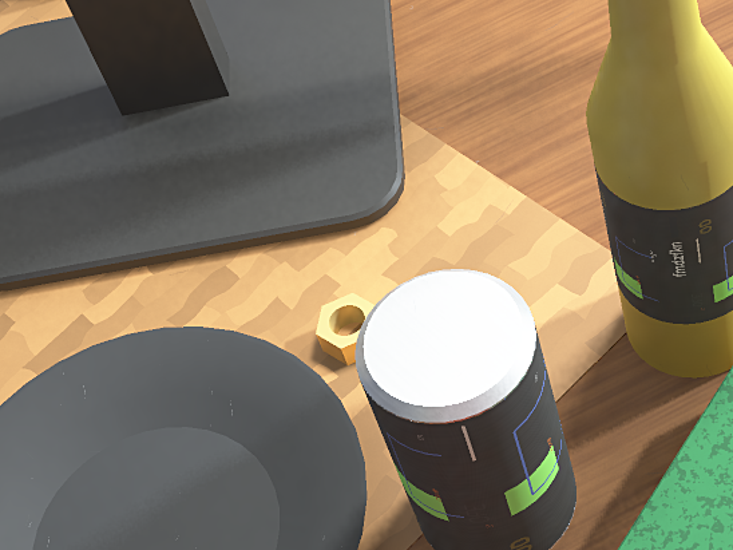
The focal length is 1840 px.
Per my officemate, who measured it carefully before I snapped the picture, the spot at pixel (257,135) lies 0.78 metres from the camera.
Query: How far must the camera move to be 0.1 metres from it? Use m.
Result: 0.68 metres
